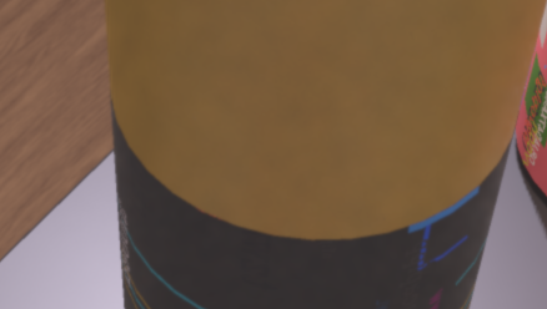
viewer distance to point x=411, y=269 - 31.6 centimeters
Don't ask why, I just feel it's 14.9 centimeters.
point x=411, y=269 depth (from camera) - 31.6 centimeters
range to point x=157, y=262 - 33.1 centimeters
